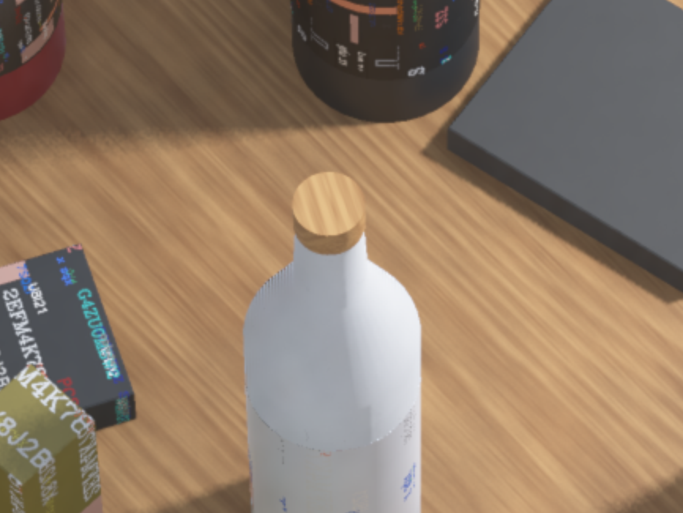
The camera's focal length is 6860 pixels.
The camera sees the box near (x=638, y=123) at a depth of 3.17 m.
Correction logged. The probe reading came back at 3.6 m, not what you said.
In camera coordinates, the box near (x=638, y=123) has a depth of 3.6 m.
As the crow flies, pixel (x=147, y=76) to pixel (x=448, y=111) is 0.16 m.
